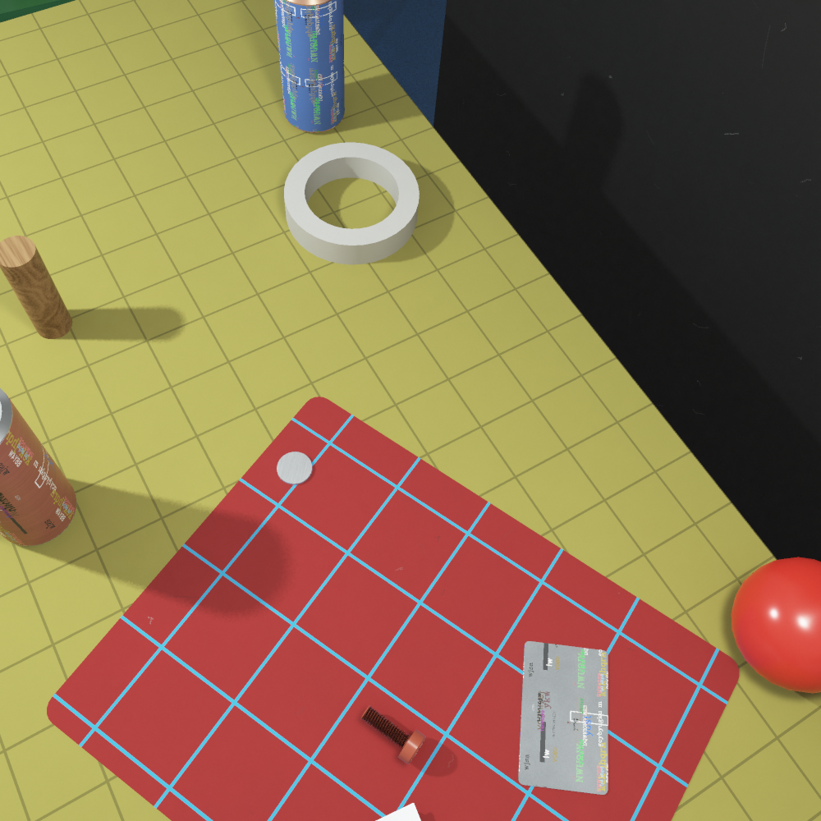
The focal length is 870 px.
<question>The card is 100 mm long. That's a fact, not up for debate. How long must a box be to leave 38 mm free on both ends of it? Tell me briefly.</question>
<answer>That comes to 176 mm.</answer>
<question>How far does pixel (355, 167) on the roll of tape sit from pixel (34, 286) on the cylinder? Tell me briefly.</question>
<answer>I get 327 mm.</answer>
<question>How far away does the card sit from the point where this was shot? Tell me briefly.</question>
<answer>The depth is 635 mm.</answer>
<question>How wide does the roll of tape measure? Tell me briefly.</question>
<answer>125 mm</answer>
